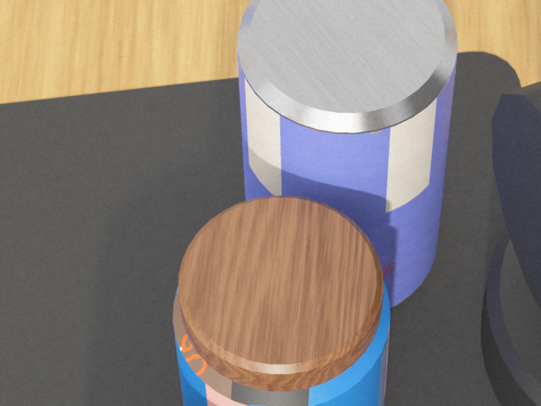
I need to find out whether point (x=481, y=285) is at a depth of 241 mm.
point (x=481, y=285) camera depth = 679 mm.
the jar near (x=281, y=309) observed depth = 568 mm.
